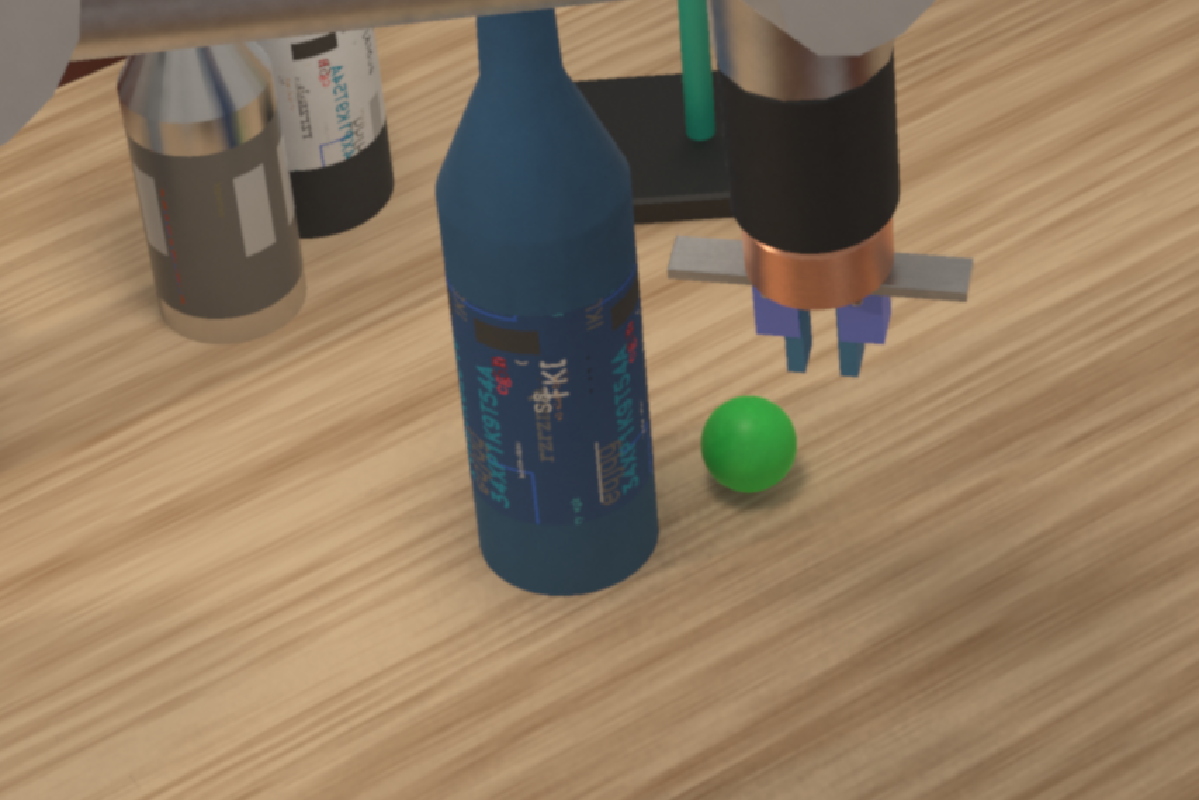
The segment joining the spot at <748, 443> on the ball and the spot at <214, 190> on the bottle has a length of 0.26 metres.
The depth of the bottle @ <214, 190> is 1.6 metres.
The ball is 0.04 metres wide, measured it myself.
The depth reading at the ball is 1.53 metres.
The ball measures 0.04 metres across.
